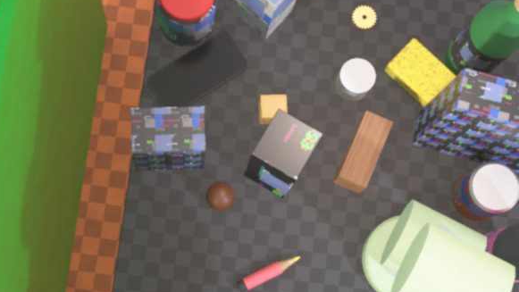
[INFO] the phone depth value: 1.61 meters
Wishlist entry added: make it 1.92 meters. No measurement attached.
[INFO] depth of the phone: 1.61 meters
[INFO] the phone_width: 0.07 meters
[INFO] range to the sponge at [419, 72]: 1.6 meters
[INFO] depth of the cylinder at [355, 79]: 1.57 meters
